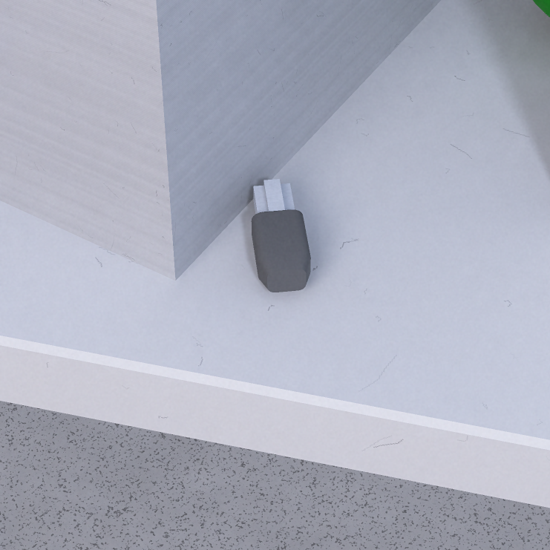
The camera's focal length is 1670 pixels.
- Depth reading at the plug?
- 0.504 m
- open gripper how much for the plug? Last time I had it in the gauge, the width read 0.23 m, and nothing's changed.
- About 0.016 m, going by the photo. Is 0.23 m a typo?
